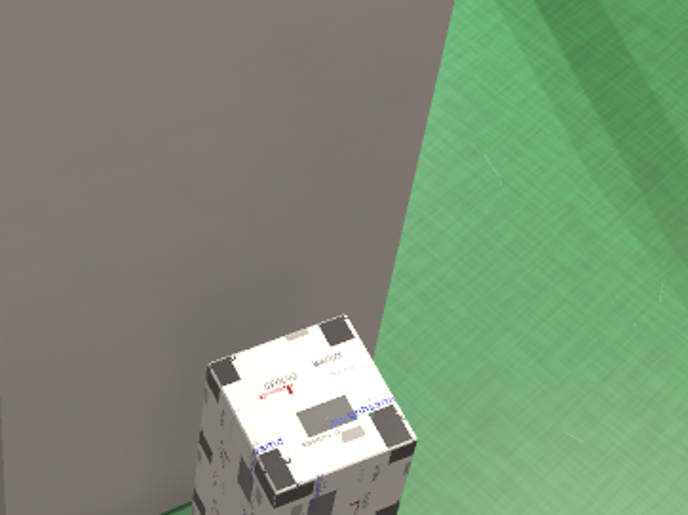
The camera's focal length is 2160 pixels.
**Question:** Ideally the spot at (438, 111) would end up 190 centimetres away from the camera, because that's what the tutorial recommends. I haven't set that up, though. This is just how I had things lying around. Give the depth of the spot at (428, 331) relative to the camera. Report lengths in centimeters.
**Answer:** Roughly 126.9 centimeters

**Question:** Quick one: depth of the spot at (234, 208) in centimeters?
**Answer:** Roughly 96.6 centimeters

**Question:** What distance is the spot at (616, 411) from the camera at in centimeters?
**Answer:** Roughly 125.2 centimeters

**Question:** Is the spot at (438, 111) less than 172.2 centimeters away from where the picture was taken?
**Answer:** Yes

